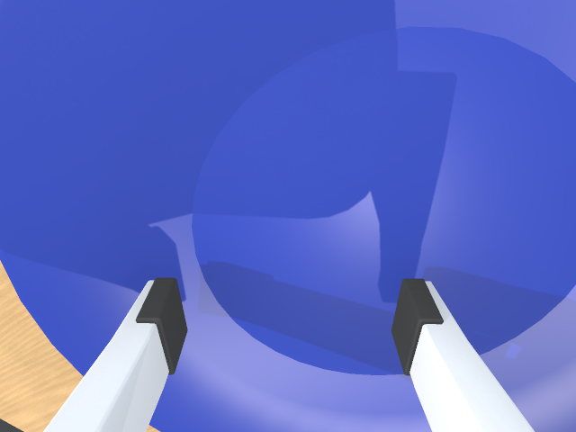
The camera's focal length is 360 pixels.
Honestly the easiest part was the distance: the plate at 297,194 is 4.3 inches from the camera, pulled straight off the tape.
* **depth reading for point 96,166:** 3.8 inches.
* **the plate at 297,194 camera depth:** 4.3 inches.
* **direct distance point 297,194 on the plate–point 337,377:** 3.5 inches.
